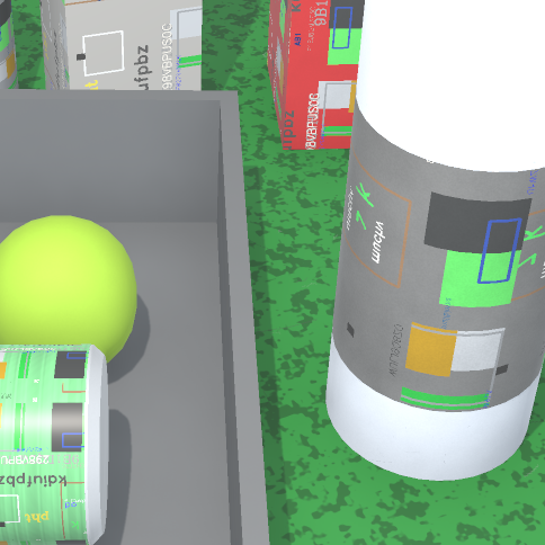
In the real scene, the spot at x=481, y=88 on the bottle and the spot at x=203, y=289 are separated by 23.3 cm, point to point.
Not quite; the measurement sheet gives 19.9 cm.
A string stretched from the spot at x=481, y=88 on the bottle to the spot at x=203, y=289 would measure 19.9 cm.
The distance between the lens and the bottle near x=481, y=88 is 36.5 cm.
